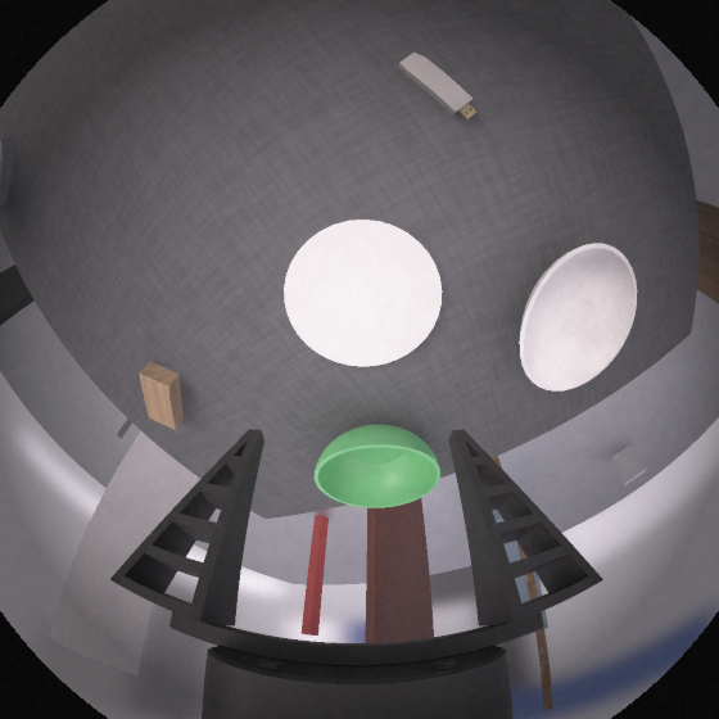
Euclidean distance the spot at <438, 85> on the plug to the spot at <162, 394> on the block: 28.3 cm
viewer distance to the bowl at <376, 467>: 24.5 cm
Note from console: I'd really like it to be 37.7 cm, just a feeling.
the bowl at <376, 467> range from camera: 24.5 cm
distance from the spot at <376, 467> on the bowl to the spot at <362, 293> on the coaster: 16.9 cm
